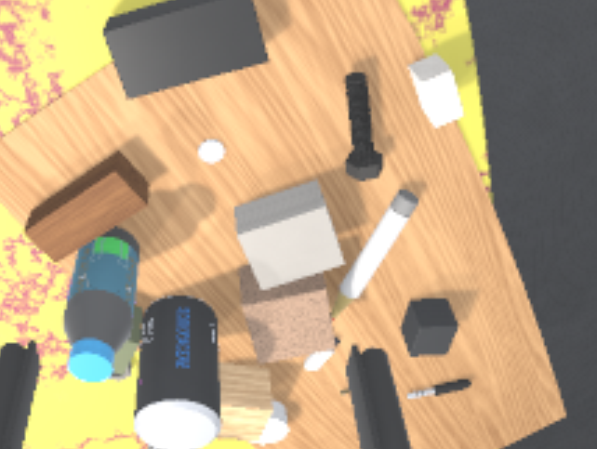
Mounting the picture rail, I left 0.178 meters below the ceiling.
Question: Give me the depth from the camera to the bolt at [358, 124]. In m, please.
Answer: 0.439 meters.

